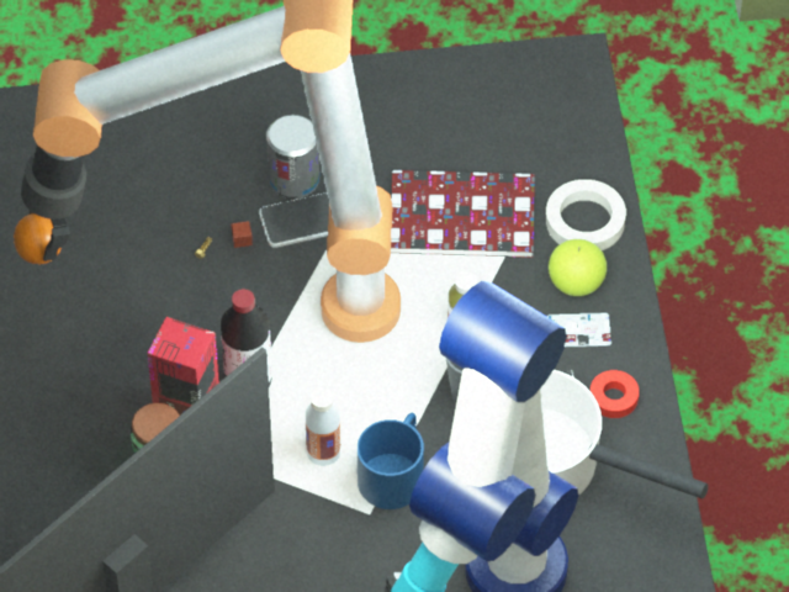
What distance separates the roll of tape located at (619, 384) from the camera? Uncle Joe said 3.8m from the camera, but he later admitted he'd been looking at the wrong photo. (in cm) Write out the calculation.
Physical size ≈ 6.1 cm
Edge pixels: (593, 394), (637, 394)
Size in pixels = 637 − 593 = 44 px
Focal length ≈ 3400 px
Depth = focal length × physical size ÷ size in pixels = 3400 × 6.1 ÷ 44 = 471.4 cm
